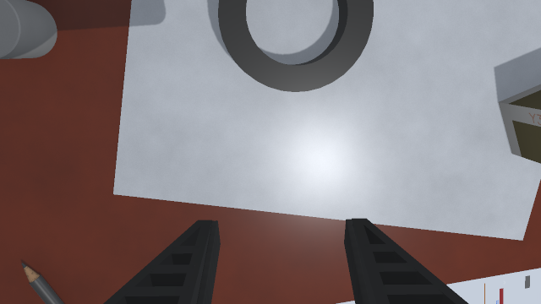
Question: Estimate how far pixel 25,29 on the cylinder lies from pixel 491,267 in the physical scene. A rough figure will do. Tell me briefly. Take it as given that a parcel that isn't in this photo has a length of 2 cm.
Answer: Approximately 43 cm.

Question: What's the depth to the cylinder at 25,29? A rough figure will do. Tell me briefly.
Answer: That's 28 cm.

